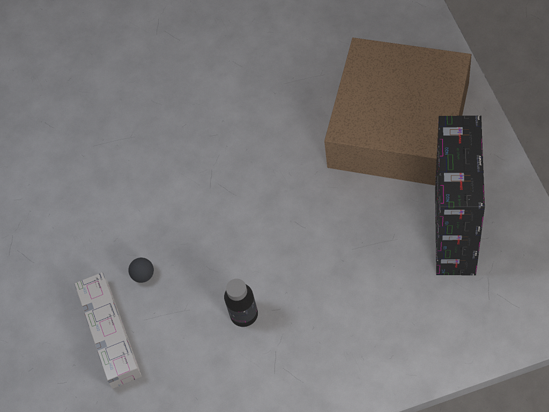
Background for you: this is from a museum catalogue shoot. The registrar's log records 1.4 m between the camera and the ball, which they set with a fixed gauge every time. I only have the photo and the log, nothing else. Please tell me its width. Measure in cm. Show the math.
Depth ≈ 140.0 cm (as stated)
Opposite edges: (128, 270), (153, 270)
Apparent size = 153 − 128 = 25 px
Focal length ≈ 1120 px
Real size = depth × apparent size / focal length = 140.0 × 25 / 1120 = 3.1 cm
